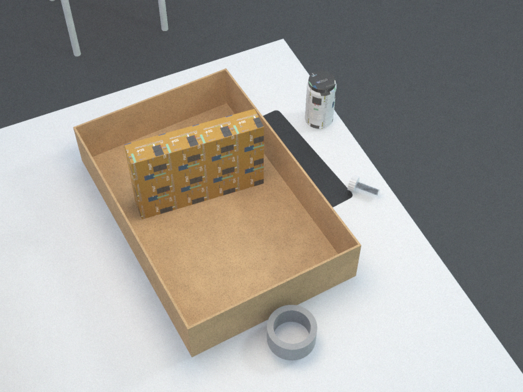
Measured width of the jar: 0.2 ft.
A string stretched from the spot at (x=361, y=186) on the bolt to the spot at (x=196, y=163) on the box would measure 1.2 ft.
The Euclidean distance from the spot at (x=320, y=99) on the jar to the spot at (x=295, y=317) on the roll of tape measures 1.6 ft.
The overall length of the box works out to 0.9 ft.
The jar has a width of 0.2 ft.
